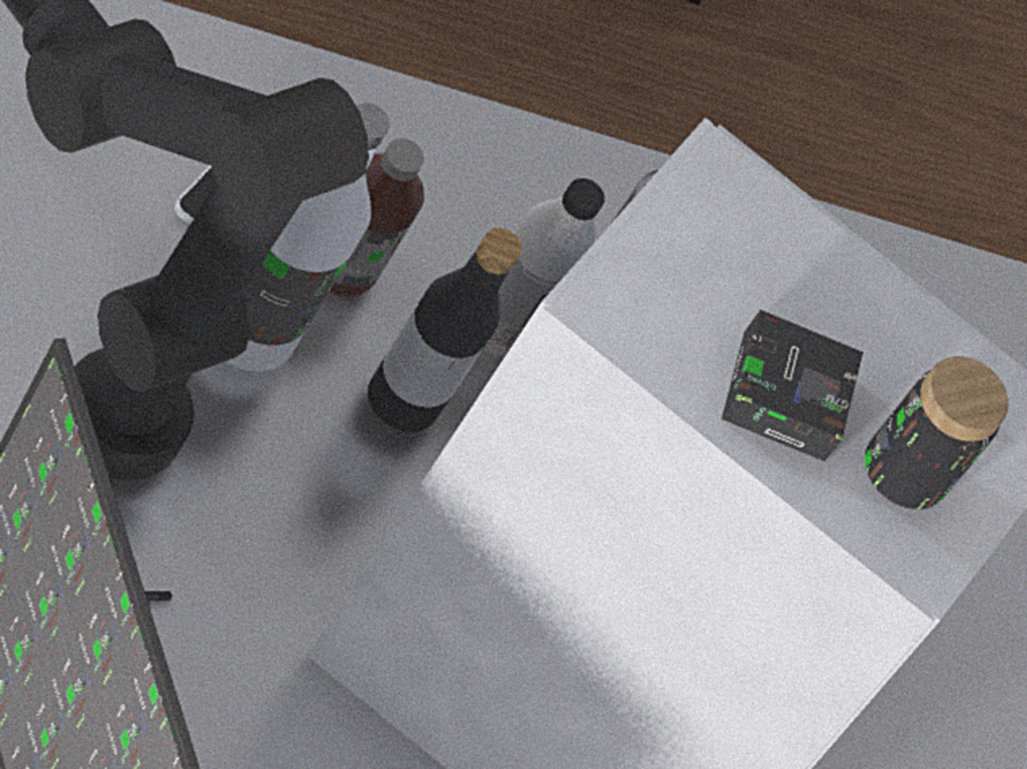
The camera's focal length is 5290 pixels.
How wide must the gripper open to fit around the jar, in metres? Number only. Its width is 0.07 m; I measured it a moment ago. 0.07
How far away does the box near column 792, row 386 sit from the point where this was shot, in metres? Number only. 4.05
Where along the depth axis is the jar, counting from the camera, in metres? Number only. 3.99
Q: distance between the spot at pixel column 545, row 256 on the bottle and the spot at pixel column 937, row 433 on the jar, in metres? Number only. 0.72
